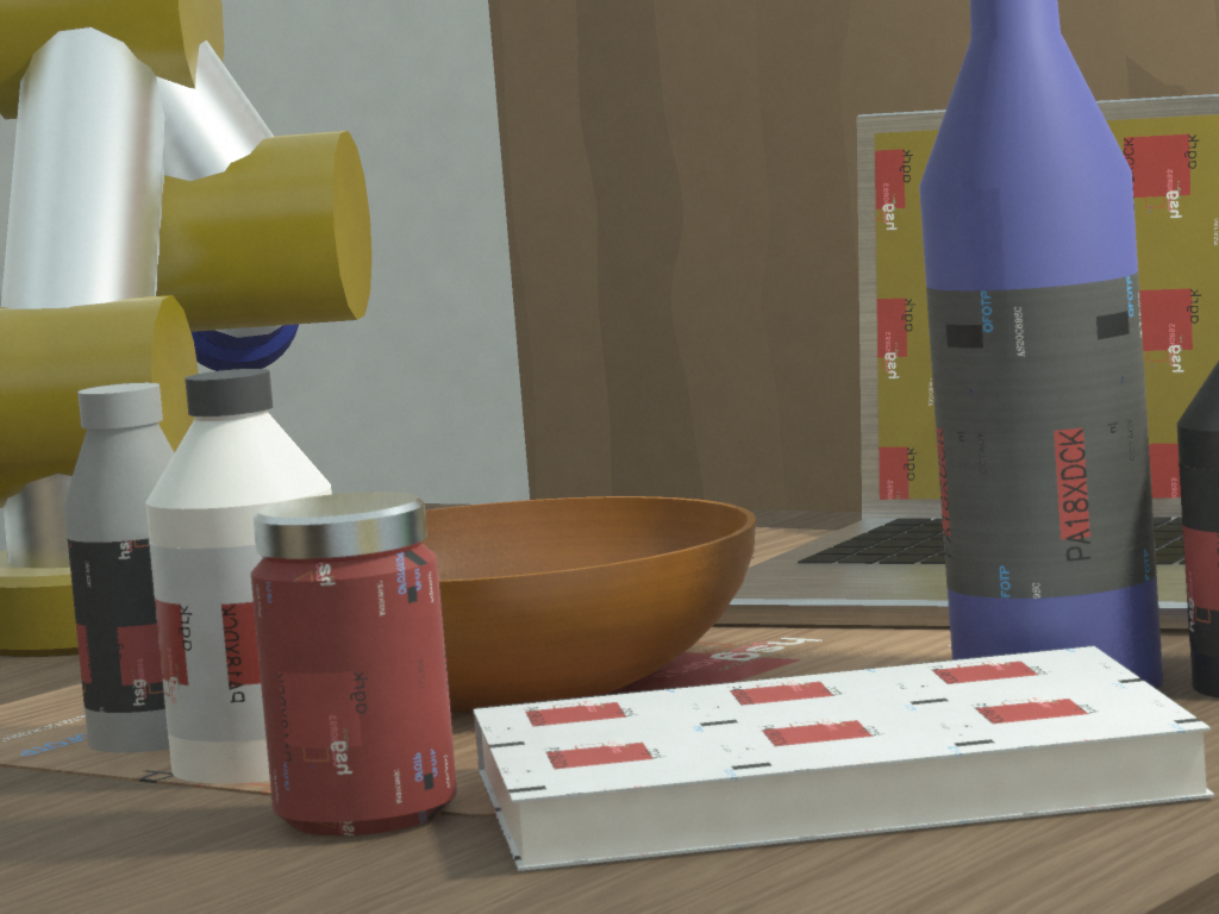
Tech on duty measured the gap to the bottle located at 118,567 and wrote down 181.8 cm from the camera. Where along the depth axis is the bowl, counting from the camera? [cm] 178.8 cm.
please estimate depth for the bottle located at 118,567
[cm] 181.8 cm.
